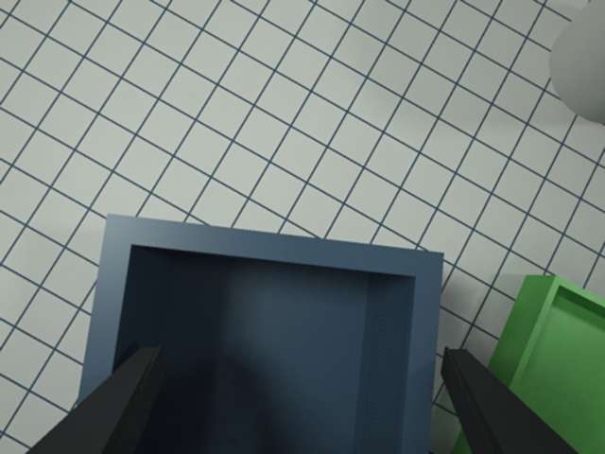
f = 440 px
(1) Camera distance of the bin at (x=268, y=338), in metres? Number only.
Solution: 0.162
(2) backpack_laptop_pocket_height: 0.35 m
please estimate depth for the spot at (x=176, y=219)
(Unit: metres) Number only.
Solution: 0.167
